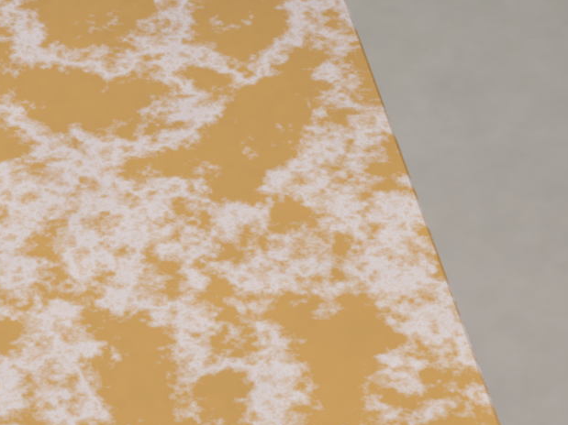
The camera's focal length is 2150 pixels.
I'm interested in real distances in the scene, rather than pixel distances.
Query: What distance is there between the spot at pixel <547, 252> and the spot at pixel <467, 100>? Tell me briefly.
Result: approx 234 mm
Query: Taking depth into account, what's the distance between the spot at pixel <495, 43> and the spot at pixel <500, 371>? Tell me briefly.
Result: Somewhere around 485 mm.
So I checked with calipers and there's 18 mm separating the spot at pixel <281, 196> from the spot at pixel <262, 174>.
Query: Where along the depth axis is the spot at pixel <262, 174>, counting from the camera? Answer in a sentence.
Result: It's 1033 mm away.
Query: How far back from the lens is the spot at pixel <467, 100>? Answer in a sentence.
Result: That's 2072 mm.
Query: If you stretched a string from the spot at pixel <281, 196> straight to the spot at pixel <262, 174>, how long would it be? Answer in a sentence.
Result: I get 18 mm.
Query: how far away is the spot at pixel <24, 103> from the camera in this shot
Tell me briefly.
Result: 1064 mm.
